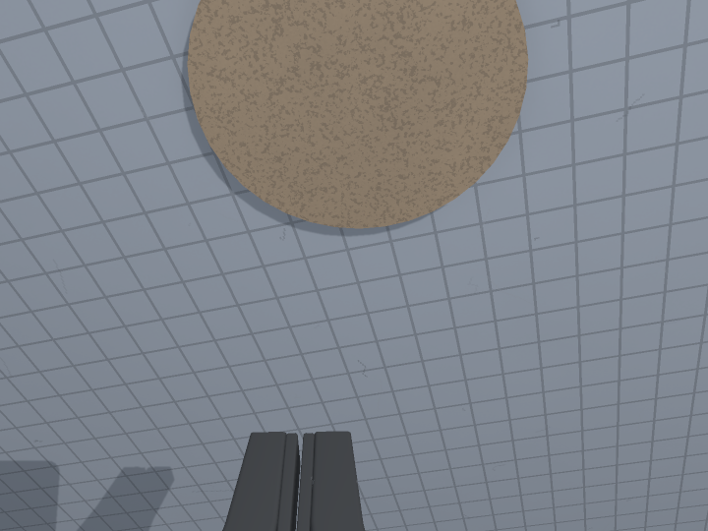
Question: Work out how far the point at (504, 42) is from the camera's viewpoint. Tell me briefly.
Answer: Approximately 158 mm.

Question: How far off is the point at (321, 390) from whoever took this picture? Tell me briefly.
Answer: I'd estimate 249 mm.

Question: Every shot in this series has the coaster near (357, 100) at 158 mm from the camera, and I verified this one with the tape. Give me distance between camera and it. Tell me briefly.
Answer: 158 mm, going by the figure you gave.

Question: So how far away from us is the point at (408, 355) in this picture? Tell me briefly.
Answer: 222 mm from the camera.

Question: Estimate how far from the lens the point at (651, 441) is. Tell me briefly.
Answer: Depth: 252 mm.

